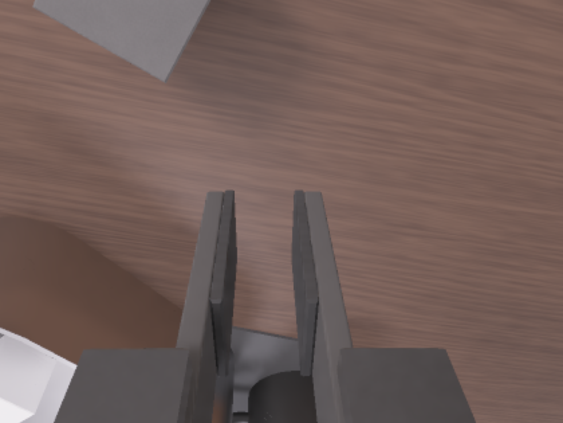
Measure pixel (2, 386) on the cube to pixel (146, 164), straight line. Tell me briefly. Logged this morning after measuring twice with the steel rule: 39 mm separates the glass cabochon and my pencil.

205 mm

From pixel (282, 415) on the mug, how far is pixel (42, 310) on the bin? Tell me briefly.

It's about 211 mm.

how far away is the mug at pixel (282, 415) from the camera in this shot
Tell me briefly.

Around 361 mm.

